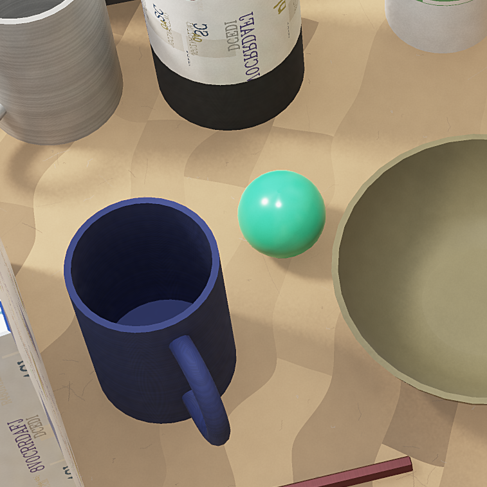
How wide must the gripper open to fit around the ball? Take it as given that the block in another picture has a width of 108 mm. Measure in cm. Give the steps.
Distance from the camera ≈ 80.4 cm
Endpoints: (237, 213), (325, 213)
Size in the image = 325 - 237 = 88 px
Focal length ≈ 1710 px
Real size = distance from the camera × size in the image / focal length = 80.4 × 88 / 1710 = 4.1 cm
